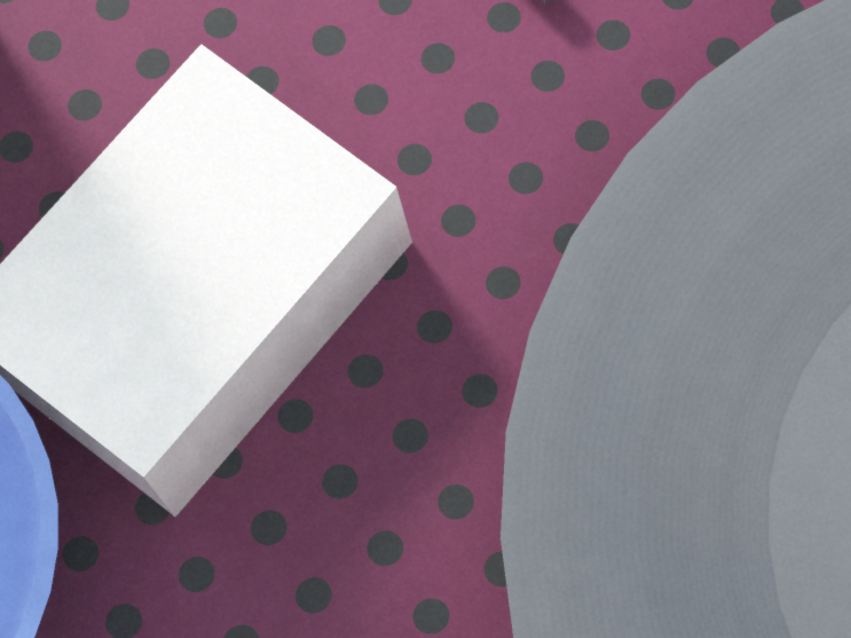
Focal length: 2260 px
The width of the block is 70 millimeters.
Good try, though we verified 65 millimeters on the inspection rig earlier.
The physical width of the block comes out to 65 millimeters.
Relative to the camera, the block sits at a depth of 373 millimeters.
